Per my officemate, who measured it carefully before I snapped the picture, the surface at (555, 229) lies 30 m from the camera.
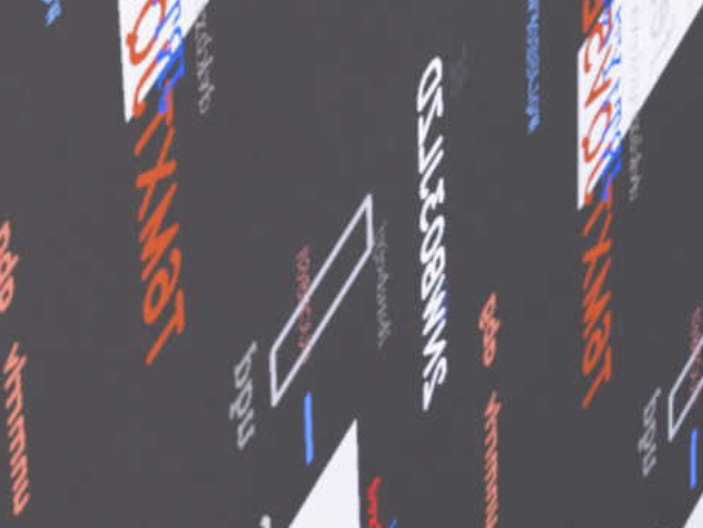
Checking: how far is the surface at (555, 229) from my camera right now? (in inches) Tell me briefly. That 30 m doesn't fit this picture. I'd estimate 29.9 in.
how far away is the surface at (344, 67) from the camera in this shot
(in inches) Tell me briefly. The camera is 26.8 in from the surface at (344, 67).
